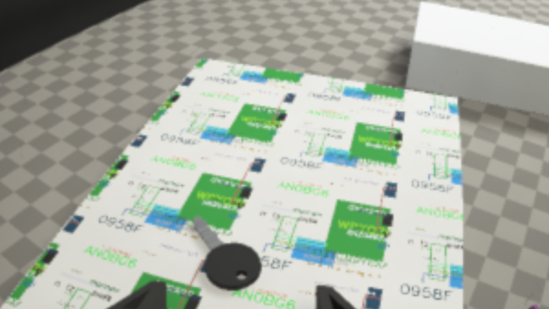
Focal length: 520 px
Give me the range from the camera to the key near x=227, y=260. About 0.185 meters
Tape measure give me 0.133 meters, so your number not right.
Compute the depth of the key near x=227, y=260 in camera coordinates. 0.133 meters
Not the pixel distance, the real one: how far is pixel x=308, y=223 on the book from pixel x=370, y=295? About 0.03 meters
